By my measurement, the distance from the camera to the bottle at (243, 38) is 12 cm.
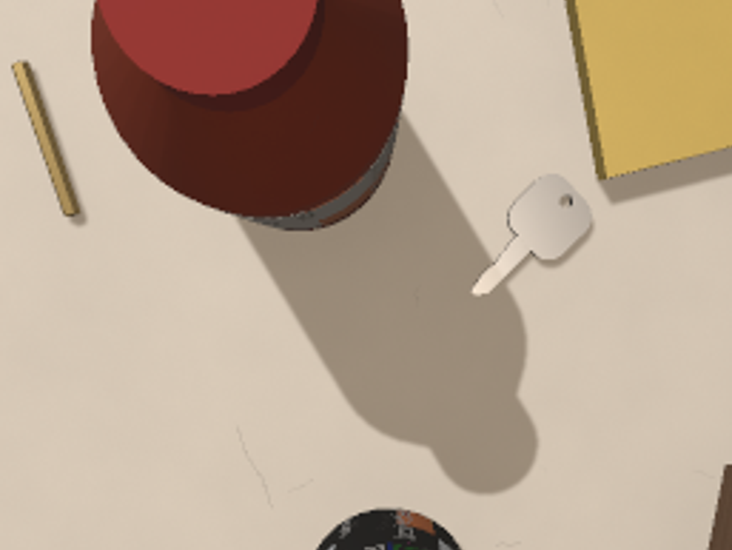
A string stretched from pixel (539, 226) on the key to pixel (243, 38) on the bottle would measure 15 cm.
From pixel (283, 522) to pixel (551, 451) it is 9 cm.
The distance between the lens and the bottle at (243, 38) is 12 cm.
